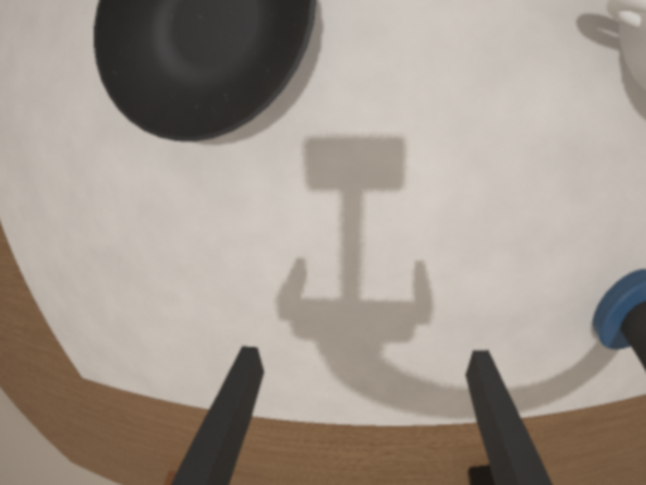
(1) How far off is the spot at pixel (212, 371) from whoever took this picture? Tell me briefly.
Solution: Around 34.9 centimetres.
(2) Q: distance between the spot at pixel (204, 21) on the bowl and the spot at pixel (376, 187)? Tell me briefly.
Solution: Estimated: 15.9 centimetres.
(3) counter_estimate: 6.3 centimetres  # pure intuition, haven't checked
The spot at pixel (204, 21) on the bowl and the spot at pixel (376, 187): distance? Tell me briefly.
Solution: ~15.9 centimetres
